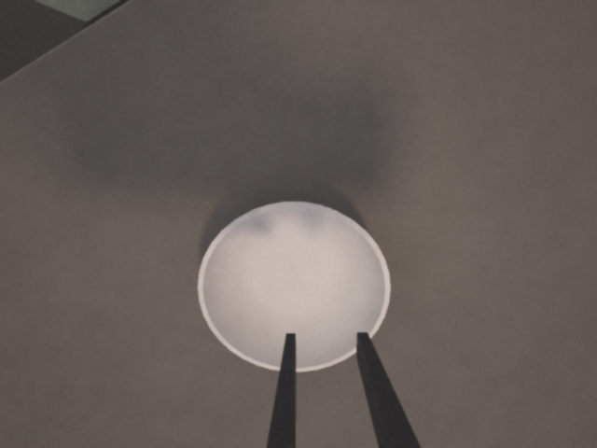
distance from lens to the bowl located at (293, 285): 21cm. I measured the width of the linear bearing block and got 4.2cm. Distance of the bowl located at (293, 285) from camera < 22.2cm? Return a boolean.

true

